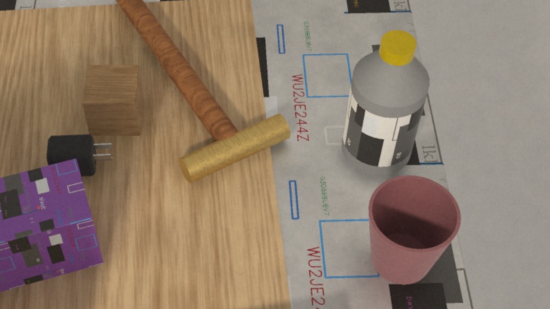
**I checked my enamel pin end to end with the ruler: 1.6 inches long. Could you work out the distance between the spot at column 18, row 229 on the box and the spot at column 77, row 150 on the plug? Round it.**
5 inches.

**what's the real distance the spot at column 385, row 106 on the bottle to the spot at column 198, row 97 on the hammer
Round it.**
8 inches.

